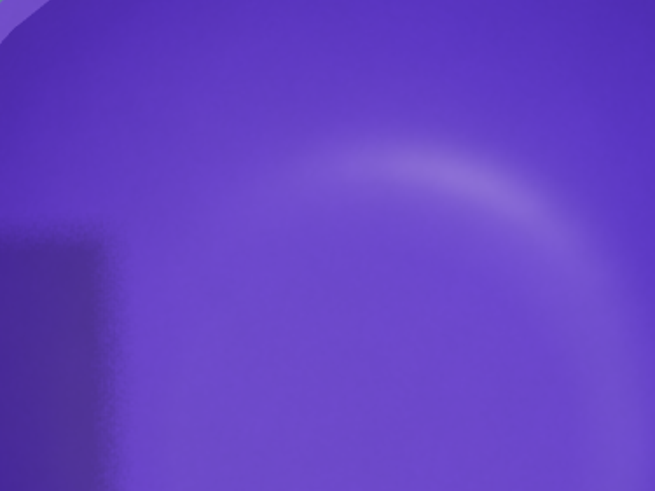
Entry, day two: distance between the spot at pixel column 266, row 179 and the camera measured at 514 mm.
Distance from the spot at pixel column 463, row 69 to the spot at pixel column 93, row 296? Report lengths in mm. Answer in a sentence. I get 62 mm.
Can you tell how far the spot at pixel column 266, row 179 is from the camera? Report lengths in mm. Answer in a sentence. The depth is 514 mm.
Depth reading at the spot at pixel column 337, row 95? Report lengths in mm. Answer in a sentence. The camera is 513 mm from the spot at pixel column 337, row 95.
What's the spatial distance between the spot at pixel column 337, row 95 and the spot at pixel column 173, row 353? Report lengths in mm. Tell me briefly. 44 mm
